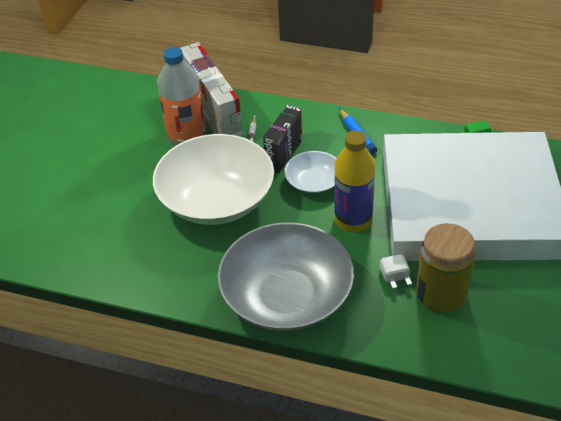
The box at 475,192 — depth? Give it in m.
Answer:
Looks like 1.26m.
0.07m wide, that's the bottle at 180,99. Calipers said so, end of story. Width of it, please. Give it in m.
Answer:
0.07m wide.
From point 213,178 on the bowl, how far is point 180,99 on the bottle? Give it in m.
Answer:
0.15m
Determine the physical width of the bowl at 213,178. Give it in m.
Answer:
0.2m
